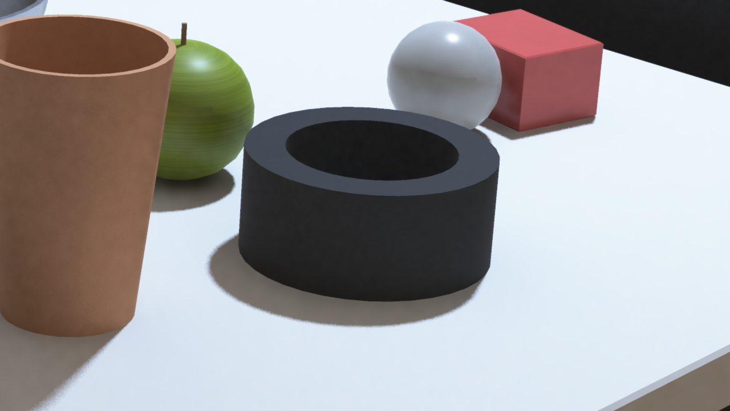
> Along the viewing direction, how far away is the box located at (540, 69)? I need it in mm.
1405 mm.
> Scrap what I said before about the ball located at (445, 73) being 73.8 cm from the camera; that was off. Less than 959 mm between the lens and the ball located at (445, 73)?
No.
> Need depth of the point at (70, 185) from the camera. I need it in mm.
1108 mm.
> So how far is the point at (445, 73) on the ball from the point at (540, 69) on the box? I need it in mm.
65 mm.
